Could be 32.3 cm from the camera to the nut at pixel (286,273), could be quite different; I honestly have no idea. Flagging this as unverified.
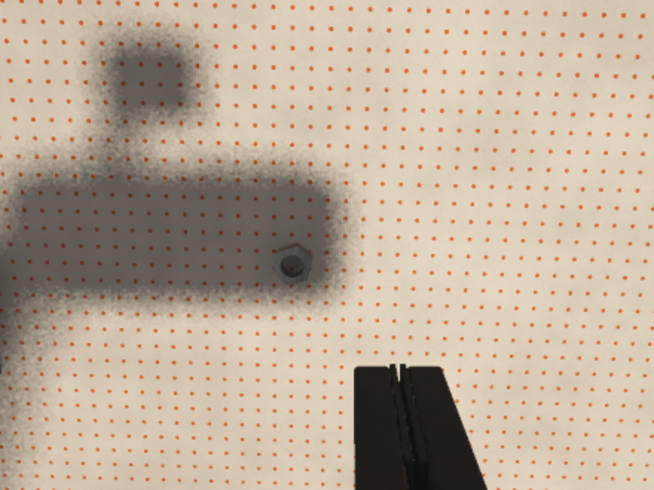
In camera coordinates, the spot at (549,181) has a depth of 23.5 cm.
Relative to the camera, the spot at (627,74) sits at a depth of 22.3 cm.
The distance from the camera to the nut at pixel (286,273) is 24.3 cm.
